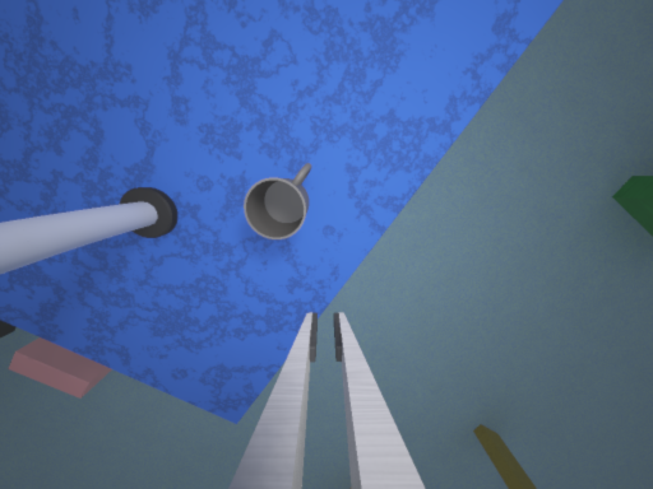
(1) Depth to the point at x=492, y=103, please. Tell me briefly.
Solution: 101.5 cm from the camera.
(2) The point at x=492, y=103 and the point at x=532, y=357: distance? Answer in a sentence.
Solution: They're about 148.4 cm apart.
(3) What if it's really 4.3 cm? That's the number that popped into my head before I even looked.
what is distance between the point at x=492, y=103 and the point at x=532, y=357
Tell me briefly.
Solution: 148.4 cm
